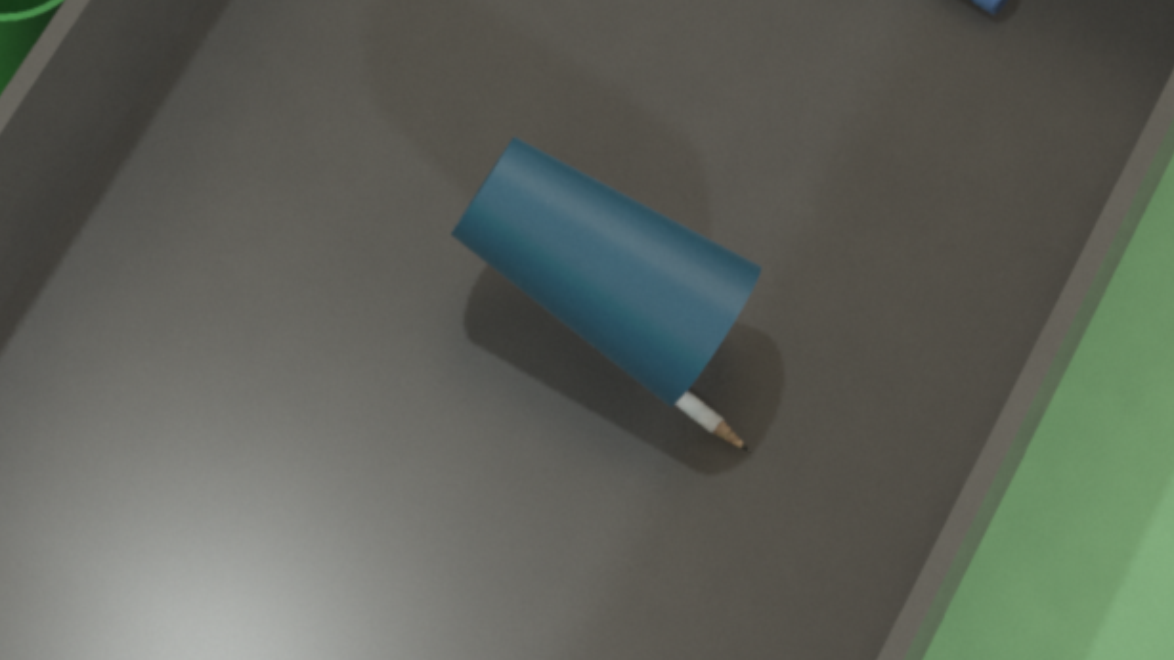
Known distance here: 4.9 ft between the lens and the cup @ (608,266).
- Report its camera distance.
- 4.9 ft.
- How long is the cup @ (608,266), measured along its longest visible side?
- 0.4 ft.
